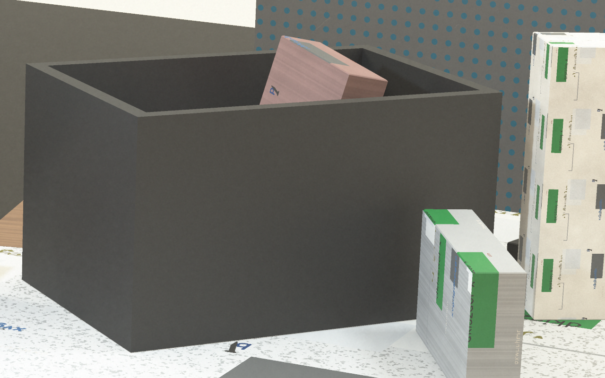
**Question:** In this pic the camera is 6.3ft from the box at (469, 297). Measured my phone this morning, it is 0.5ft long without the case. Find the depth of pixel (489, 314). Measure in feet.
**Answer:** Depth: 6.3ft.

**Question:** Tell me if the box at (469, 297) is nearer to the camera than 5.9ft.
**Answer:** no

